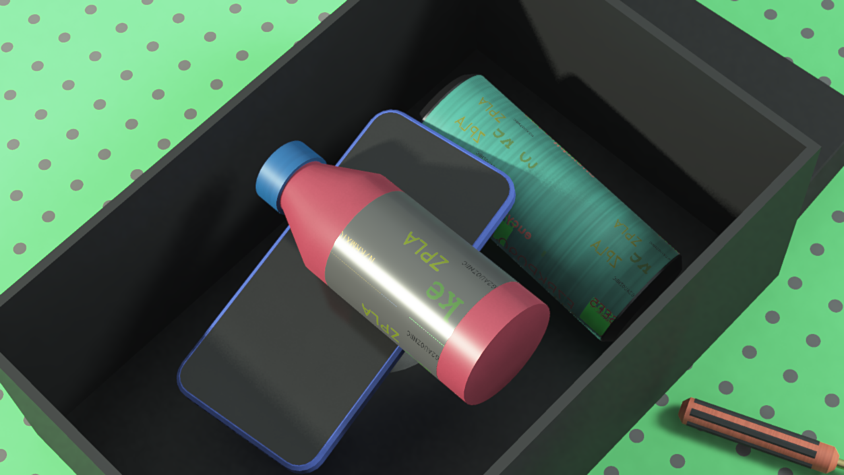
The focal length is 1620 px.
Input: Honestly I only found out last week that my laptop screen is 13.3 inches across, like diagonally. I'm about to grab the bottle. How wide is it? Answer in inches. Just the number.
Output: 2
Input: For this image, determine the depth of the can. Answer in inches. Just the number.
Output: 28.3
